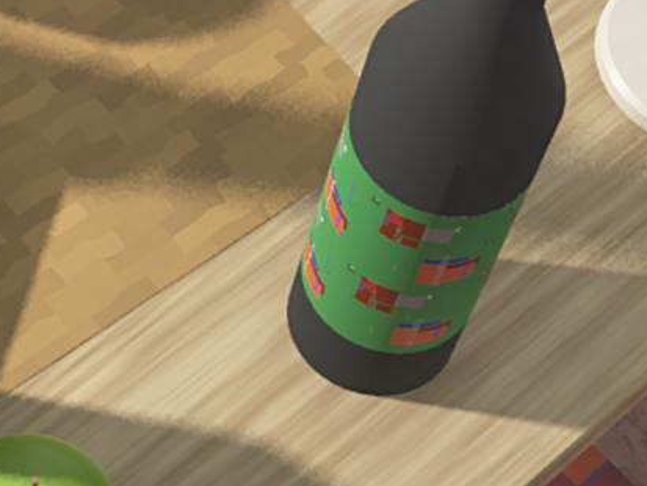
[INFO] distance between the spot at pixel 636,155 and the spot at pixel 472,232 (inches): 8.7
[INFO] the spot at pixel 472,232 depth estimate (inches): 37.6
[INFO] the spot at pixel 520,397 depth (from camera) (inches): 42.5
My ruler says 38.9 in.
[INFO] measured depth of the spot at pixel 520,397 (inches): 38.9
